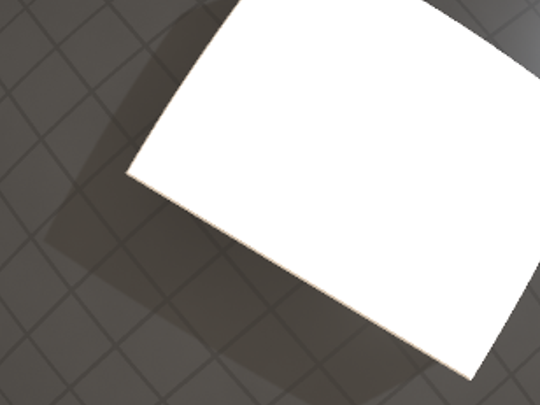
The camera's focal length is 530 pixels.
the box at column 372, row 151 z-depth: 16.1 centimetres
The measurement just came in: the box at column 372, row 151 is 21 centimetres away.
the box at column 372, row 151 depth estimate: 21 centimetres
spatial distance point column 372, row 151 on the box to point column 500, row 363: 13.1 centimetres
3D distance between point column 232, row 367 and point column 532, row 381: 15.7 centimetres
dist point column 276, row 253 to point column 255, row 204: 2.1 centimetres
